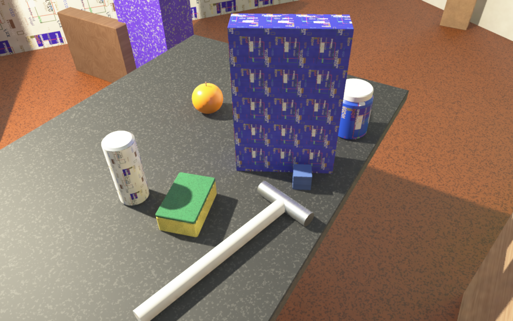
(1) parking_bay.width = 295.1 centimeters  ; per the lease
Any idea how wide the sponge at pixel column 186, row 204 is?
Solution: 7.7 centimeters.
